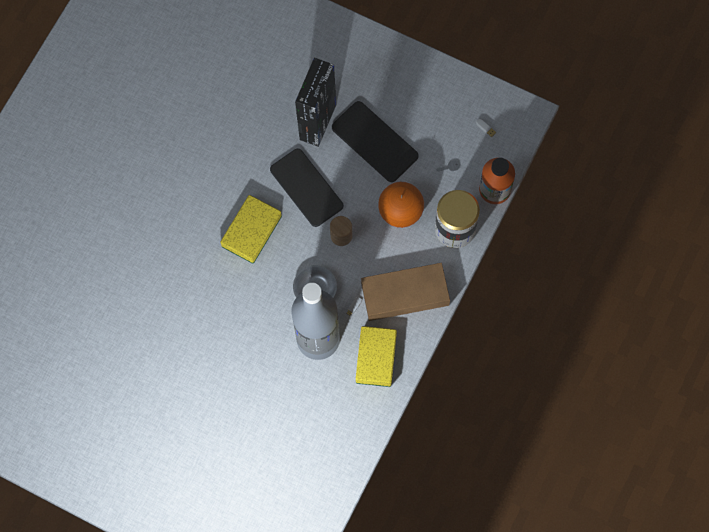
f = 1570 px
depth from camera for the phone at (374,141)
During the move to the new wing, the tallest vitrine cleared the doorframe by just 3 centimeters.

Approx. 286 centimeters

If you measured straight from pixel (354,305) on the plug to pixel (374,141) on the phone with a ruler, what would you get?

Approx. 31 centimeters

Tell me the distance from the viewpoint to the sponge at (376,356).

Approx. 272 centimeters

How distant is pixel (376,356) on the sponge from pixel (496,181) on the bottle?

Approx. 37 centimeters

